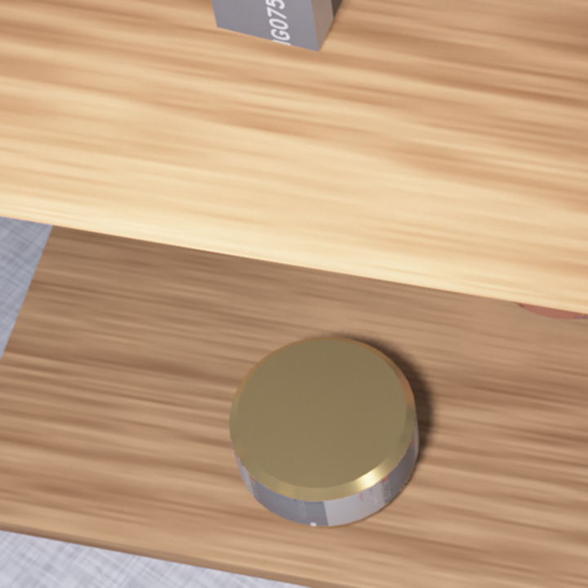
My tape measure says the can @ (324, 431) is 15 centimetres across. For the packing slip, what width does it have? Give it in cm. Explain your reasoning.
Actual size = 15.0 cm (given)
So the width is 15.0 cm.
